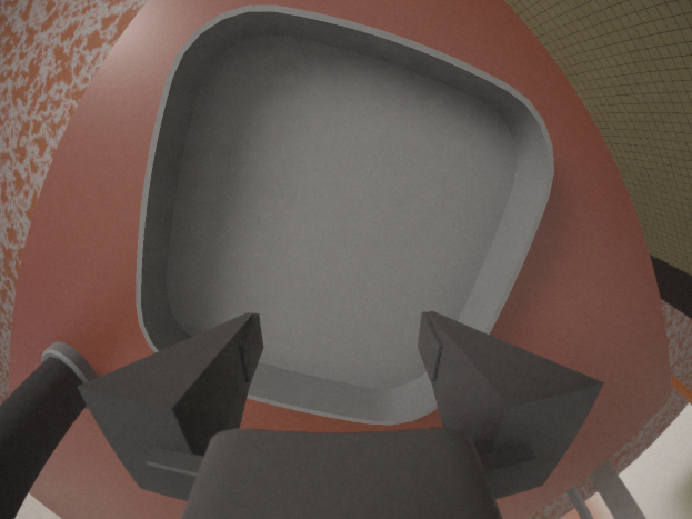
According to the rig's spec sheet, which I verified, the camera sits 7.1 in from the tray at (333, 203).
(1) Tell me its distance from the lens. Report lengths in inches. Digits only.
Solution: 7.1
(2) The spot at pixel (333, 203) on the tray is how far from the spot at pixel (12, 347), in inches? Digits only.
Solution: 16.3
